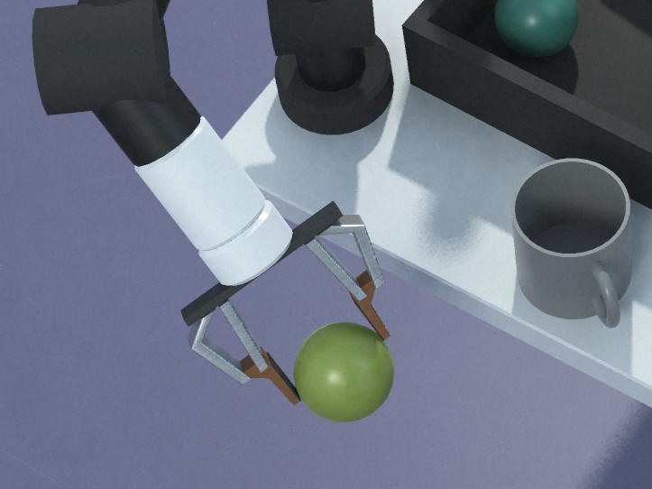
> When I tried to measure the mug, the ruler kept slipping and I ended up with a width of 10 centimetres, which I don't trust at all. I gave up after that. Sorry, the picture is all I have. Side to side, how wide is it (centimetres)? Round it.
Roughly 8 centimetres.
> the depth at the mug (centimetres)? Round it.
Roughly 193 centimetres.
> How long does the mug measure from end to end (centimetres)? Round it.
It's about 12 centimetres long.
